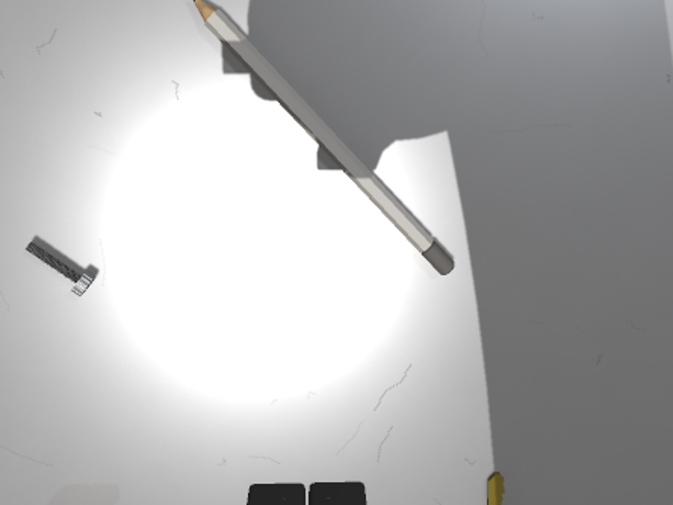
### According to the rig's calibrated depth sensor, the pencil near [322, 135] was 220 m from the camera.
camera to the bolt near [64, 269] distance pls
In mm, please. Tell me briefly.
Roughly 230 millimetres.

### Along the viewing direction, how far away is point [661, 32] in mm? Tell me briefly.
About 221 millimetres.

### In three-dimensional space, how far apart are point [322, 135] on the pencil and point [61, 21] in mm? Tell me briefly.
About 96 millimetres, straight-line.

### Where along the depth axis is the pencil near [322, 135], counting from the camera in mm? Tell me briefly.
That 220 m doesn't fit this picture. I'd estimate 220 millimetres.

